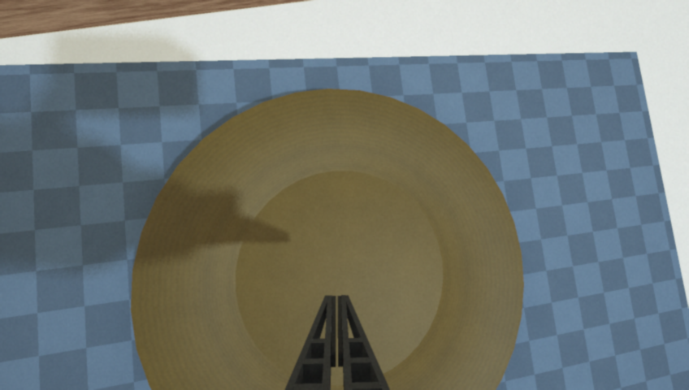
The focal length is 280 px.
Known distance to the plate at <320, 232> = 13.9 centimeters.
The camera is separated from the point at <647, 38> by 18.8 centimeters.
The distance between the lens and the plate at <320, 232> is 13.9 centimeters.
